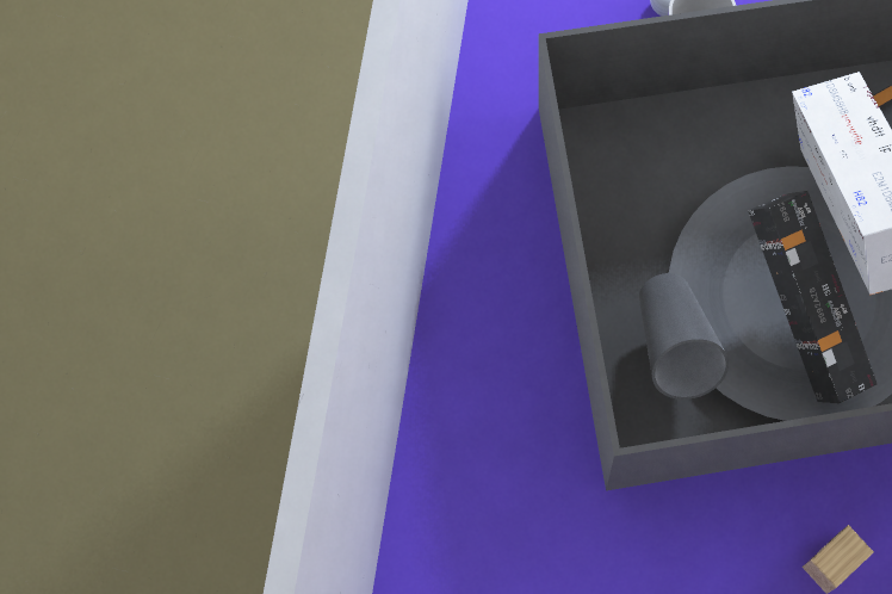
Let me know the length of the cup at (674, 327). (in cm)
12
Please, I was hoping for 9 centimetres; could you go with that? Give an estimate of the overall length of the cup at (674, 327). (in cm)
12
